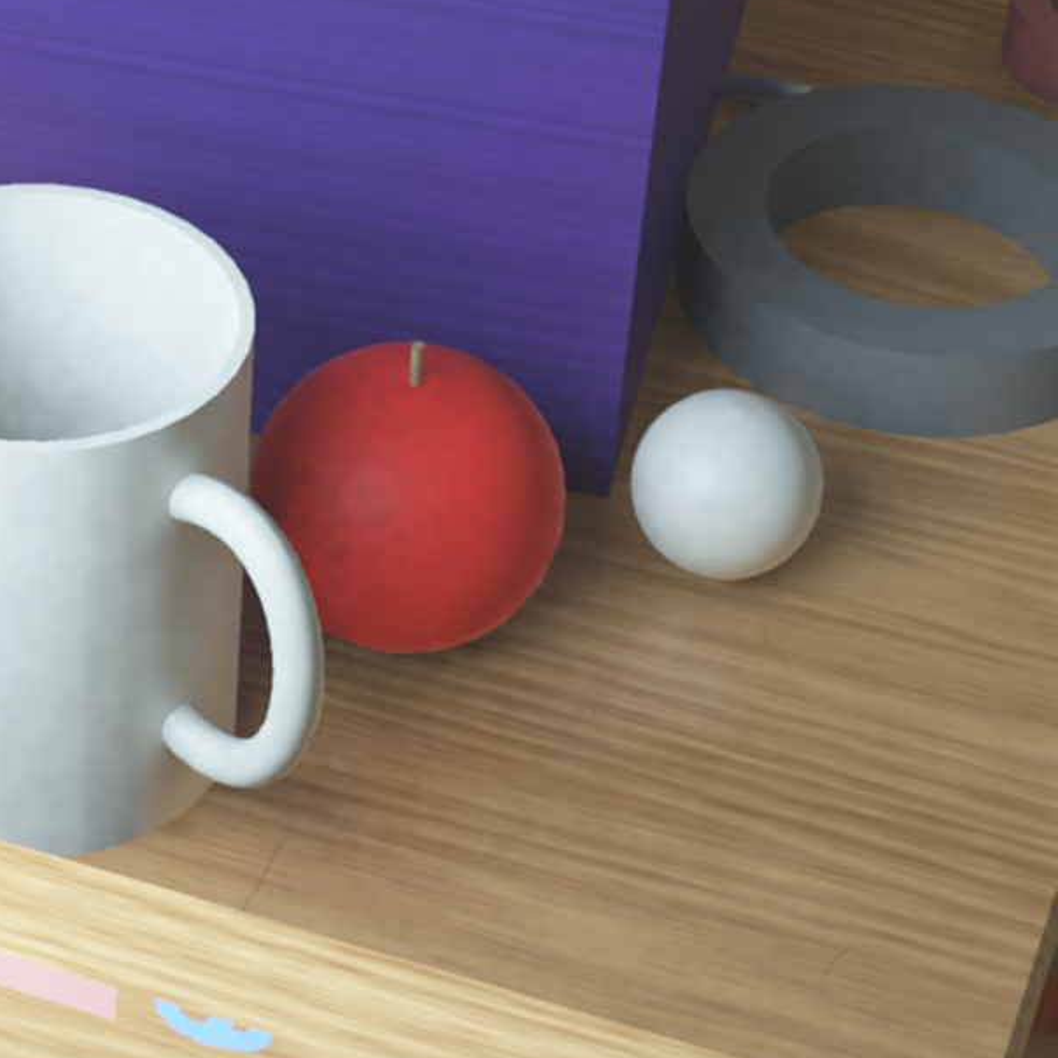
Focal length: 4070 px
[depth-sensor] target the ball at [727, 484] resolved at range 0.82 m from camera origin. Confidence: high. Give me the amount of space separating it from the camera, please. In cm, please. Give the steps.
Distance = 82.0 cm (your figure)
No estimate is needed, so the answer is 82.0 cm.
